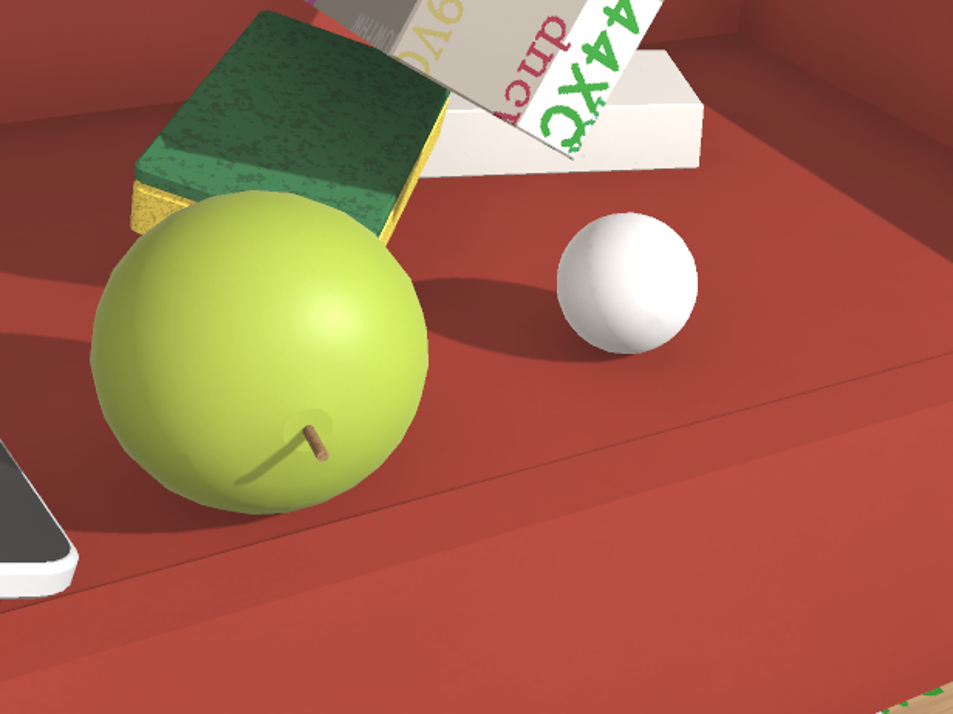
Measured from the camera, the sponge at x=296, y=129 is 382 mm away.
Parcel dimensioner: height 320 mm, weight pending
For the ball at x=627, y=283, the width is 38 mm.
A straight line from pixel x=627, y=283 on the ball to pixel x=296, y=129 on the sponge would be 119 mm long.
